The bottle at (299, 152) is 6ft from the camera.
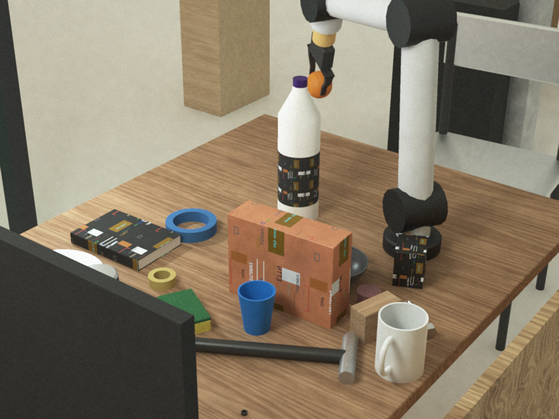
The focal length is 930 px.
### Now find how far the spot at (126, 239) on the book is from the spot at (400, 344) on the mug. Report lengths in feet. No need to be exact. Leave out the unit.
2

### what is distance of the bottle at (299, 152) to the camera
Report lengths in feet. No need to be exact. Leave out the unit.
6

